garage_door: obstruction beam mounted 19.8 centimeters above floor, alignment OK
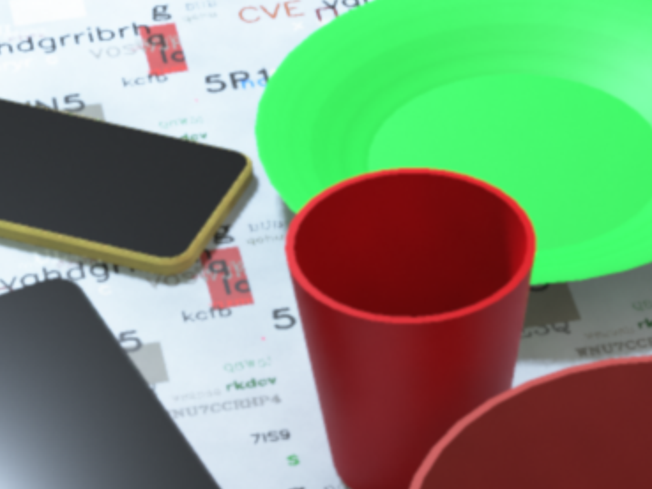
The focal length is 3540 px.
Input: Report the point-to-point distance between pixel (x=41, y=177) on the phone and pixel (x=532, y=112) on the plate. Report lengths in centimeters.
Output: 19.8
